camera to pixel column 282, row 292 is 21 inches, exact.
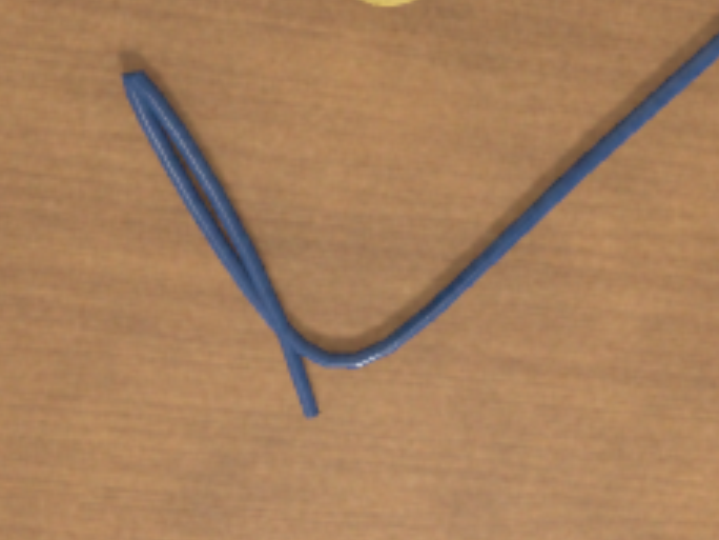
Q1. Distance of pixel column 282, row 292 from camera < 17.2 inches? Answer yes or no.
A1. No

